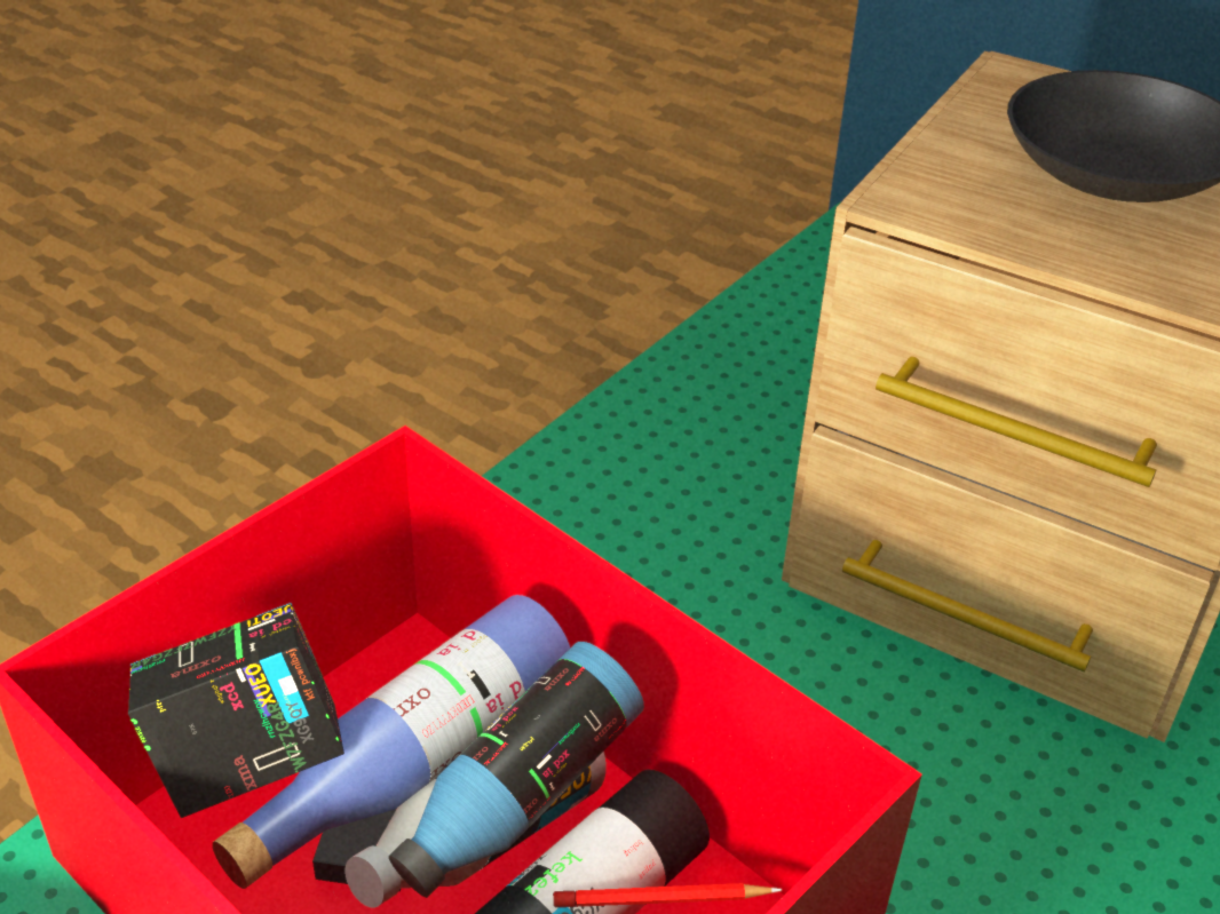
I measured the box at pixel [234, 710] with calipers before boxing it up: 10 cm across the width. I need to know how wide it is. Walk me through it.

True span = 10.0 cm, as given
No estimate is needed, so the answer is 10.0 cm.
